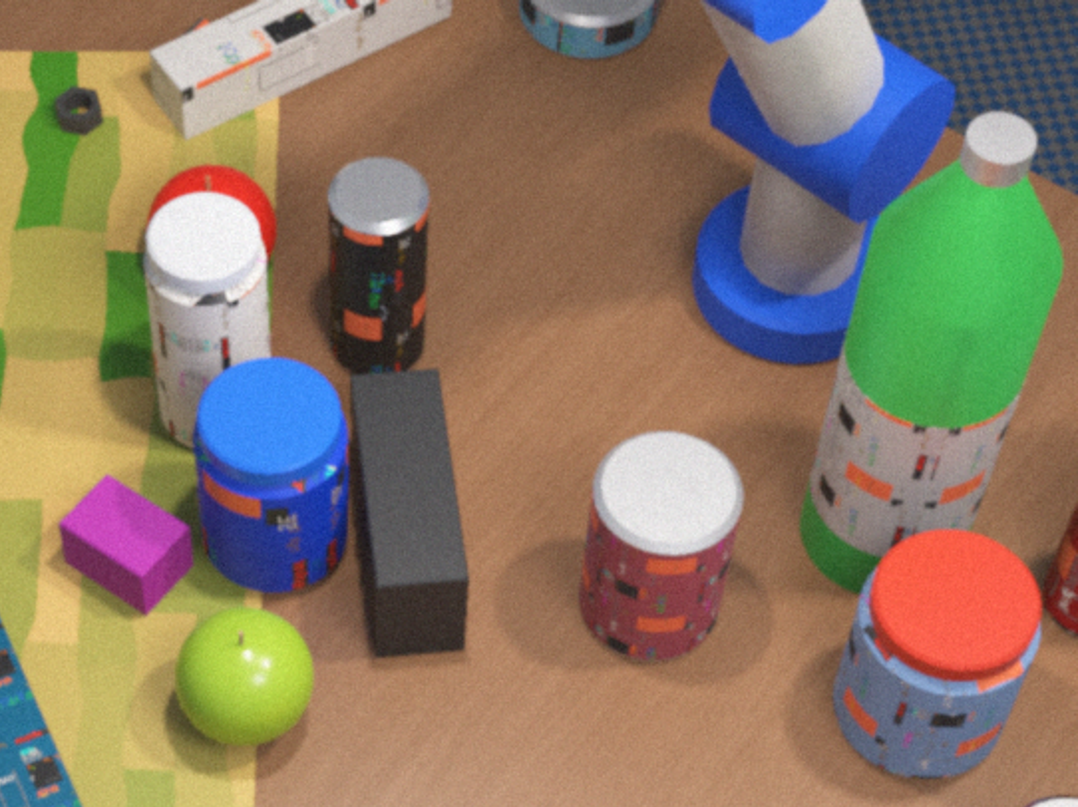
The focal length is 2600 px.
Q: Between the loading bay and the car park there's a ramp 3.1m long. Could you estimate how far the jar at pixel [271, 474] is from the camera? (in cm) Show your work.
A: Real size ≈ 7.6 cm
Edge pixels: (197, 475), (347, 475)
Size in pixels = 347 - 197 = 150 px
Depth = focal length × real size / size in pixels = 2600 × 7.6 / 150 = 131.7 cm
